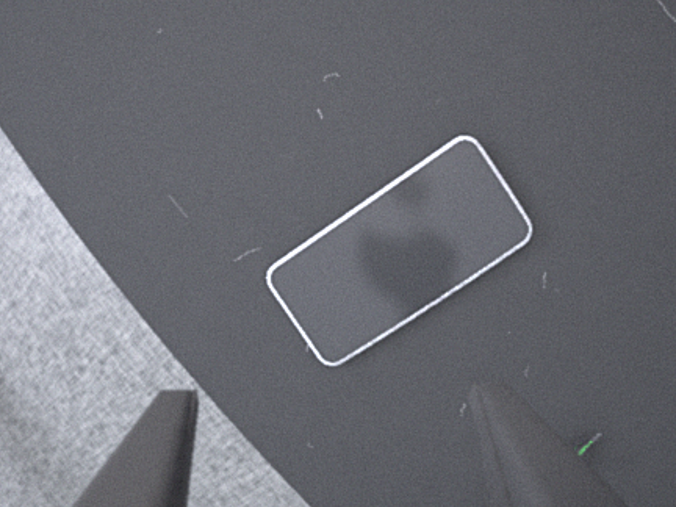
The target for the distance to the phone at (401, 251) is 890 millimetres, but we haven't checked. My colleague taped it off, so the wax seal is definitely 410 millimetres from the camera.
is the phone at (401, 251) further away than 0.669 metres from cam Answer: No.
